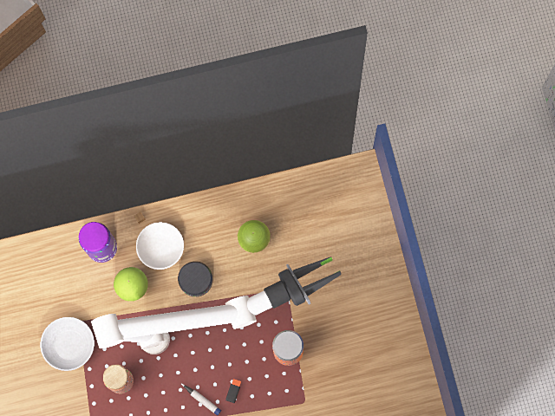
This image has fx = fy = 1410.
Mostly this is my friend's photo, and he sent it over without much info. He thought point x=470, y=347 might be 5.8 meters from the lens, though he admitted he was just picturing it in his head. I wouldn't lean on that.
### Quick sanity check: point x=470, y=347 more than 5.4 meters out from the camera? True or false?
false

